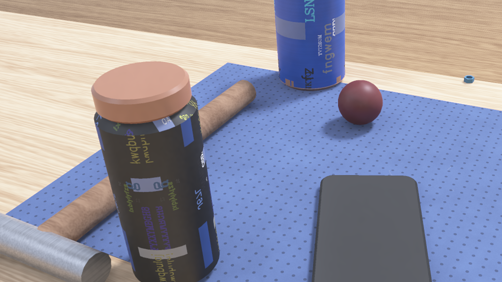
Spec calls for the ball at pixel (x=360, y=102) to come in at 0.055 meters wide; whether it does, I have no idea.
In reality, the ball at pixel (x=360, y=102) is 0.042 meters wide.
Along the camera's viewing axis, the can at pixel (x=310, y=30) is 0.603 meters out.
